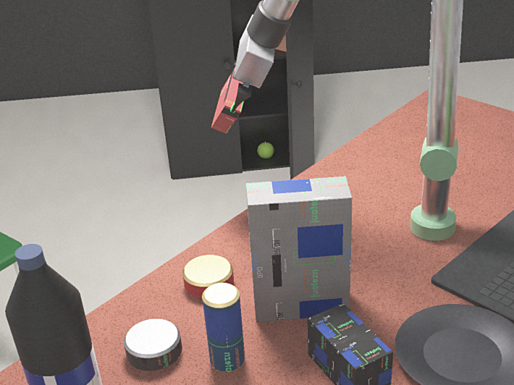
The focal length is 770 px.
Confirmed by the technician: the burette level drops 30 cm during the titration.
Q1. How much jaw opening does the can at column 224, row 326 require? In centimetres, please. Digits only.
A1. 5

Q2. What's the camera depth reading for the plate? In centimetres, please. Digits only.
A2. 116.4

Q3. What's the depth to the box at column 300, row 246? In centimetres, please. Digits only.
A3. 115.2

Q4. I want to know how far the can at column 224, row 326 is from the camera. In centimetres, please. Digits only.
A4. 108.6

